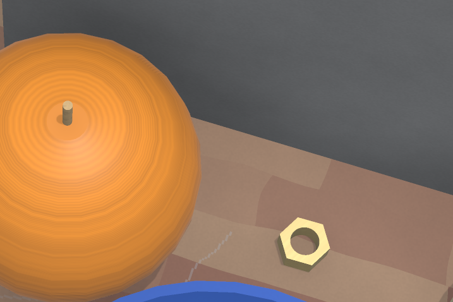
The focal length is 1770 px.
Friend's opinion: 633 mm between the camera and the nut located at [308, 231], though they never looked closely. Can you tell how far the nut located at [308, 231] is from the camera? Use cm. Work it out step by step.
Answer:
True span ≈ 1.5 cm
Endpoints: (278, 237), (328, 251)
Apparent span = √((328 − 278)² + (251 − 237)²) = 52 px
Depth = focal length × true span ÷ apparent span = 1770 × 1.5 ÷ 52 = 51.1 cm
